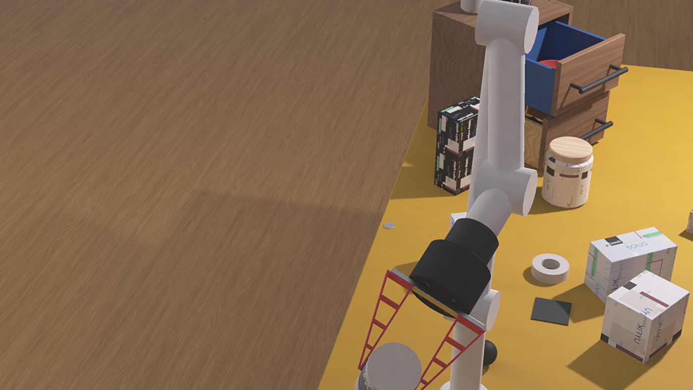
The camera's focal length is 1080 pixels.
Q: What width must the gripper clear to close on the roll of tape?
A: 0.06 m
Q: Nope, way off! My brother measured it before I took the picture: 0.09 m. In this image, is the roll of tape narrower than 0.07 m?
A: nope
